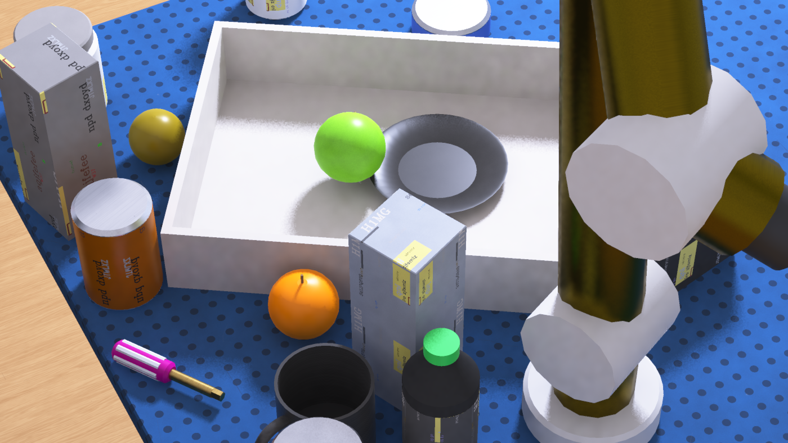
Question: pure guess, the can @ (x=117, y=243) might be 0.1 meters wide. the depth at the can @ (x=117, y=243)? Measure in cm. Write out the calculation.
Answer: Real span ≈ 7.2 cm
Opposite edges: (78, 251), (157, 236)
Apparent span = sqrt((157 - 78)^2 + (251 - 236)^2) = 80 px
Focal length ≈ 1860 px
Depth = focal length * real span / apparent span = 1860 * 7.2 / 80 = 167.4 cm
